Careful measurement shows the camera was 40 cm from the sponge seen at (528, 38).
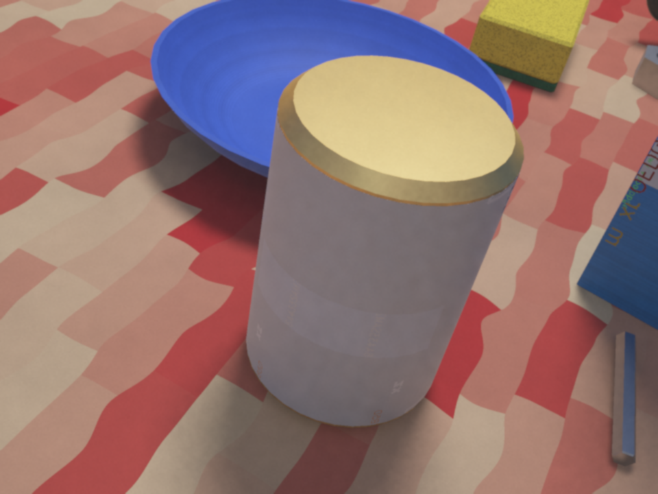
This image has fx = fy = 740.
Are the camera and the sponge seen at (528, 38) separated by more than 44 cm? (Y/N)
N.

